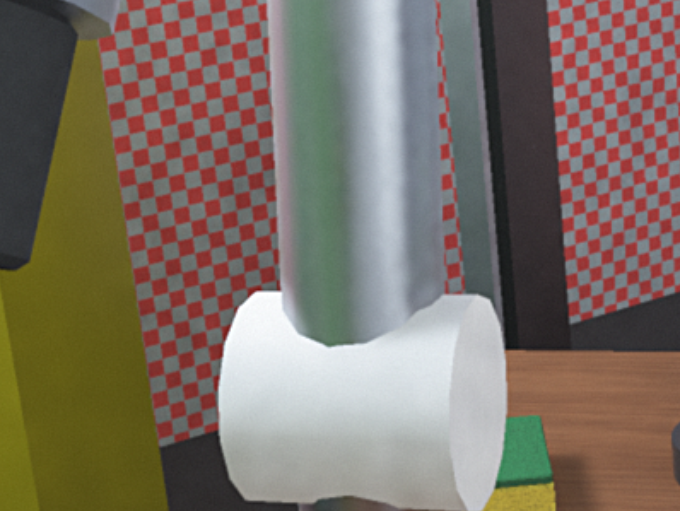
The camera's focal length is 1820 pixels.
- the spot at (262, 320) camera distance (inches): 33.4
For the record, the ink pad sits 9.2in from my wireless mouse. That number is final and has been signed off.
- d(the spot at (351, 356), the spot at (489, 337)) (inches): 3.1
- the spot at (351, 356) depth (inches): 32.3
